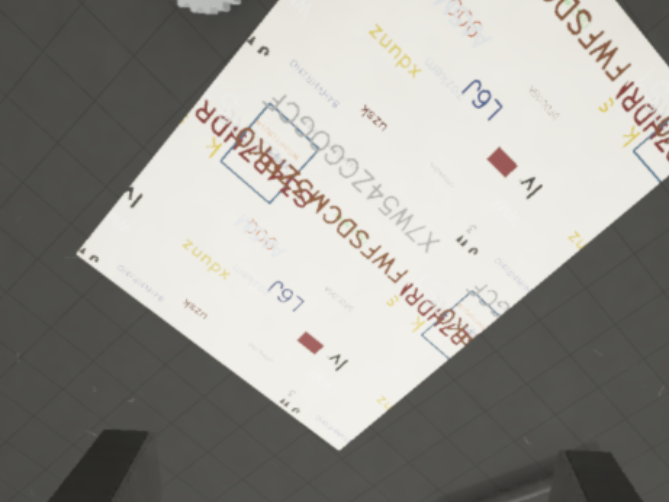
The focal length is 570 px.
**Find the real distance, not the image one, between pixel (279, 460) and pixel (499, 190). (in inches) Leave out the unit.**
9.3

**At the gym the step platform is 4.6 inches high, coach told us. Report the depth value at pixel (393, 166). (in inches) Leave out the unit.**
12.4

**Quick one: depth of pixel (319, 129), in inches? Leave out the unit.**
12.2

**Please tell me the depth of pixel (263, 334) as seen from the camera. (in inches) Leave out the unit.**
14.1

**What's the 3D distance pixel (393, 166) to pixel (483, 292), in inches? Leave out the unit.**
3.7

